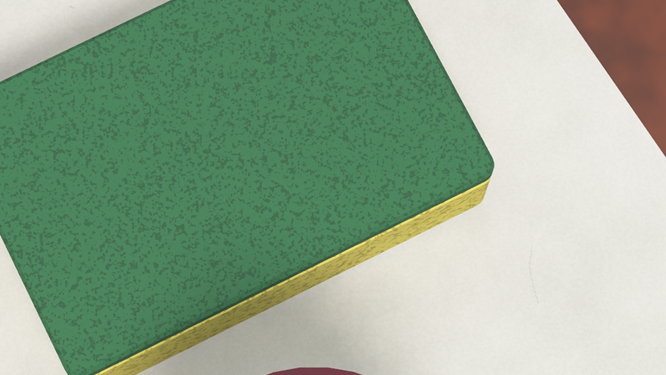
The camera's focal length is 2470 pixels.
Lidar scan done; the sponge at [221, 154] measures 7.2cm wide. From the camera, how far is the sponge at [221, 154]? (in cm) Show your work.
Physical size = 7.2 cm (as stated)
Endpoints: (153, 8), (294, 295)
Size in the image = sqrt((294 - 153)**2 + (295 - 8)**2) = 320 px
Depth = focal length * physical size / size in the image = 2470 * 7.2 / 320 = 55.6 cm
